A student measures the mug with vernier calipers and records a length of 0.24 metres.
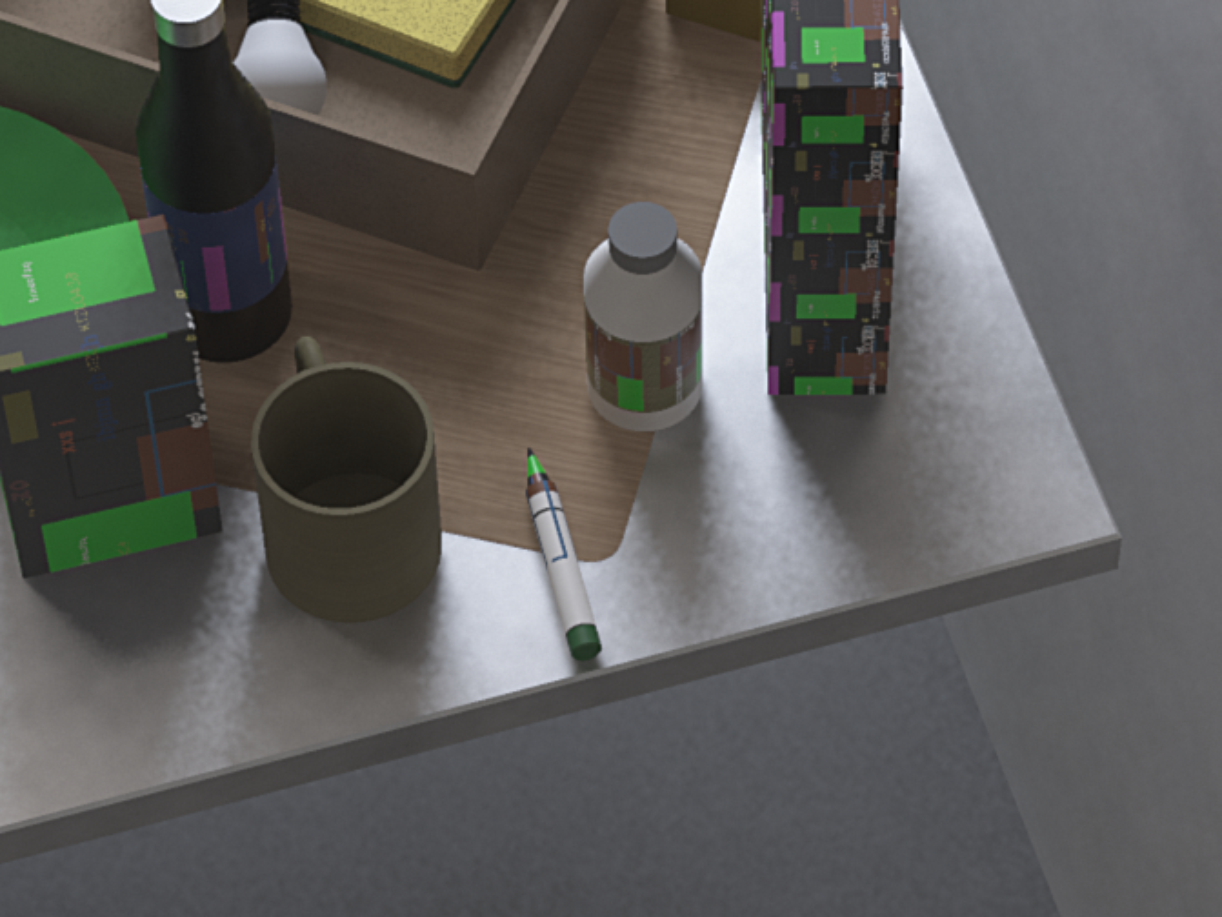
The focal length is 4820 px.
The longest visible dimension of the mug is 0.24 metres.
